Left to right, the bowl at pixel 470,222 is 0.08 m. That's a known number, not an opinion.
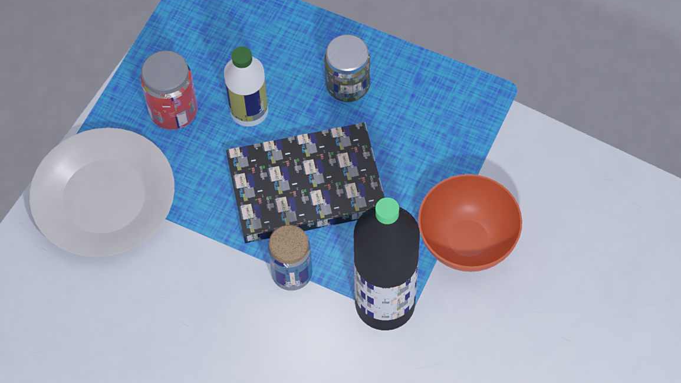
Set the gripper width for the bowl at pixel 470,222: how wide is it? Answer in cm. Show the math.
Physical span = 8.0 cm (your figure)
No estimate is needed, so the answer is 8.0 cm.
